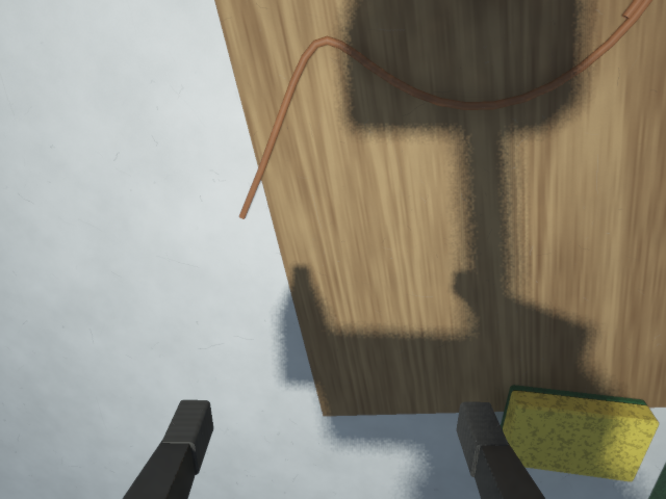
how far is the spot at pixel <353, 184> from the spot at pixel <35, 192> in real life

11 in

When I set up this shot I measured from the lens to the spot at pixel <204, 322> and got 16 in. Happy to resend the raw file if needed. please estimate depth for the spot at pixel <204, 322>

16 in

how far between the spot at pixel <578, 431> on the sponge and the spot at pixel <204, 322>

13 in

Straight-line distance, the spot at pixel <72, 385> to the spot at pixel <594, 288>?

20 in

